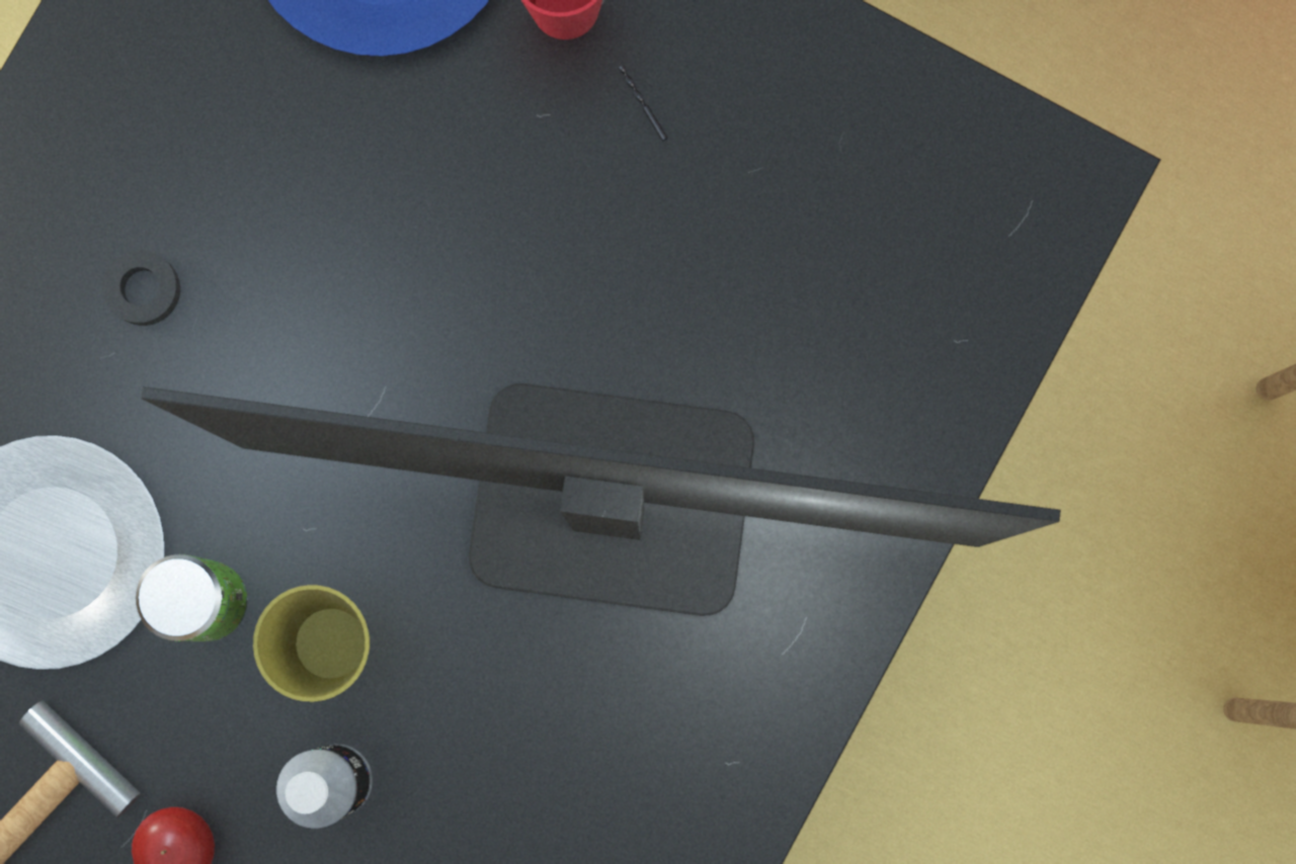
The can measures 0.06 m across.
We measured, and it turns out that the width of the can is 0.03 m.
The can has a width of 0.03 m.
